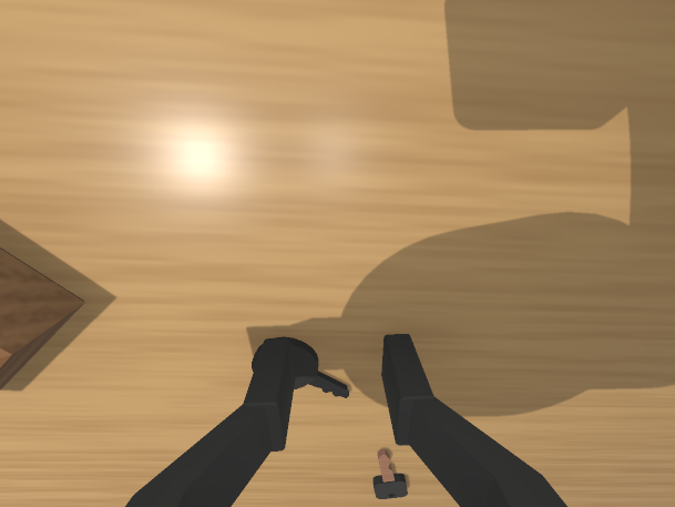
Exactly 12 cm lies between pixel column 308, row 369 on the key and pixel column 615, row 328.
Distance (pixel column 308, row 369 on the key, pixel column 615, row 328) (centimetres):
12
